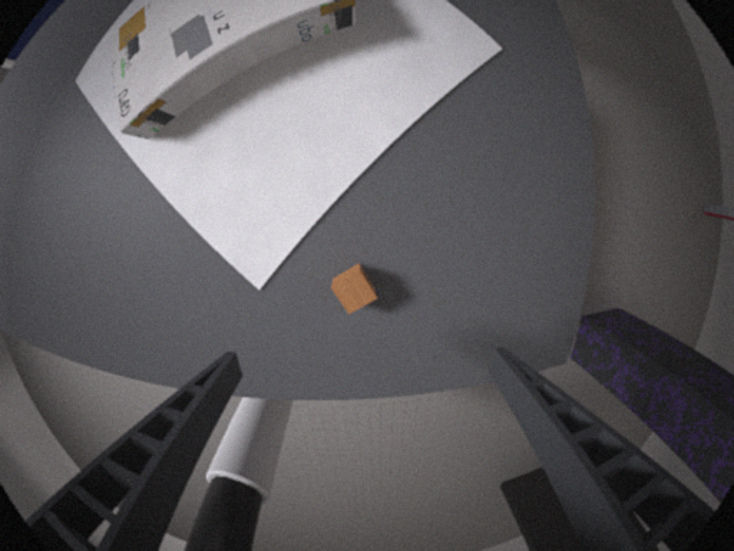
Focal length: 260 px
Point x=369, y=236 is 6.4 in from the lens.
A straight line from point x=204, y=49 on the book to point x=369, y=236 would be 6.4 in long.
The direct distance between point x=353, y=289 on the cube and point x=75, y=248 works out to 11.5 in.
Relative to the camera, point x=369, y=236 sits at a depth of 6.4 in.
